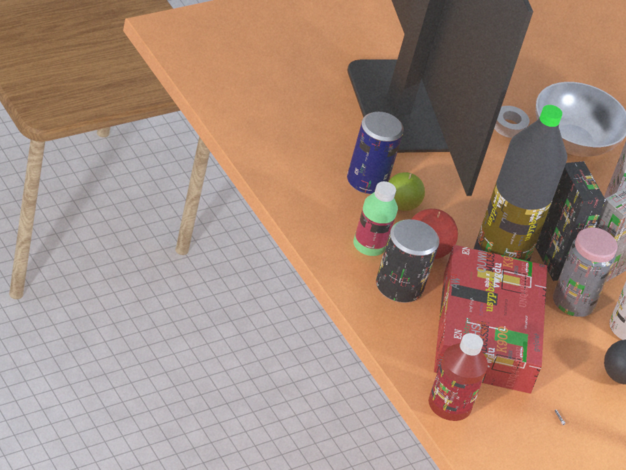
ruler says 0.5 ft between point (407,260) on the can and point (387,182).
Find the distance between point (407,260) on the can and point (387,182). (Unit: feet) 0.5 ft
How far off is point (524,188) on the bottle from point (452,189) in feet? 1 ft
